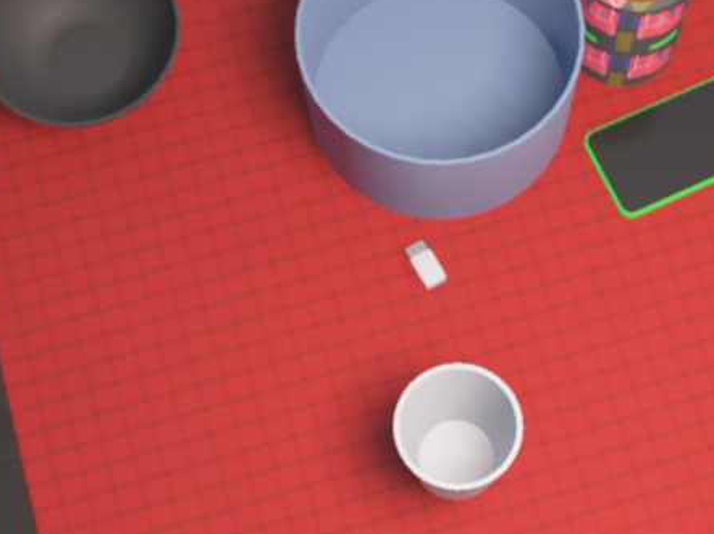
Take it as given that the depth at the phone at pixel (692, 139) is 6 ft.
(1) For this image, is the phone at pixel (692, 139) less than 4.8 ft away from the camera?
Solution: no
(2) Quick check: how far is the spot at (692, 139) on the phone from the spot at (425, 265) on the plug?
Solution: approximately 1 ft
